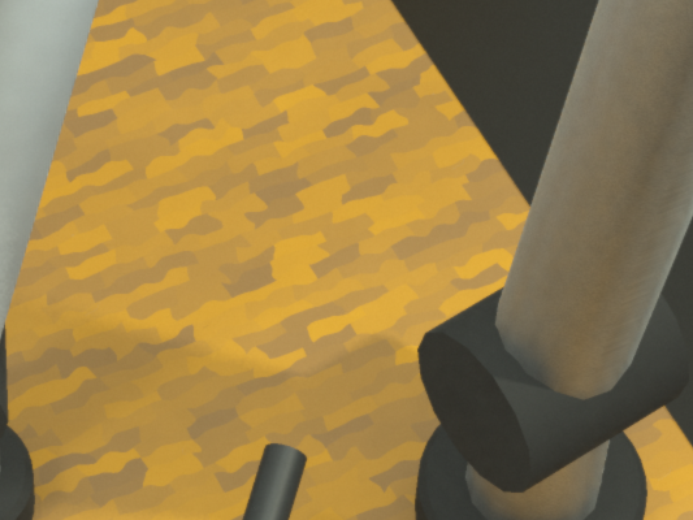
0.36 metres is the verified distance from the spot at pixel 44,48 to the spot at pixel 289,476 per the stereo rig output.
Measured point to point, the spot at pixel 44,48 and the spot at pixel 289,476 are 0.36 metres apart.
